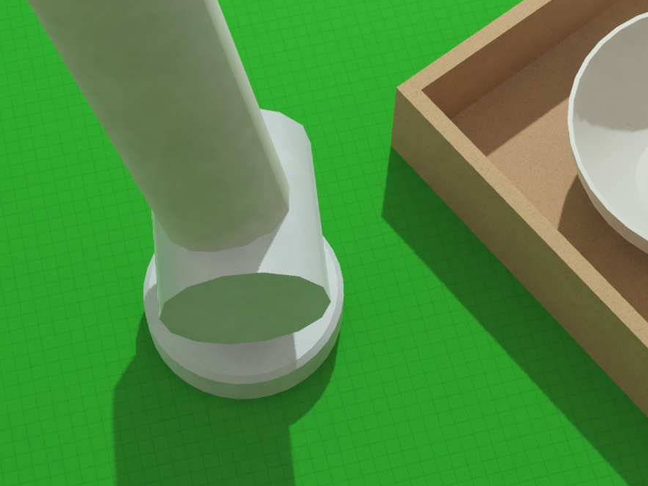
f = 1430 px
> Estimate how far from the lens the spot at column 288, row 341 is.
90.8cm
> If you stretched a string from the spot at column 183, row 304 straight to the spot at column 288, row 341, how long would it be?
11.8cm
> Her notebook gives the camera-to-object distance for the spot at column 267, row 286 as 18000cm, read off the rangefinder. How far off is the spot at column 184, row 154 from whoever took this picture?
69.3cm
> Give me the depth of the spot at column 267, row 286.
18000cm can't be right. It looks like about 80cm.
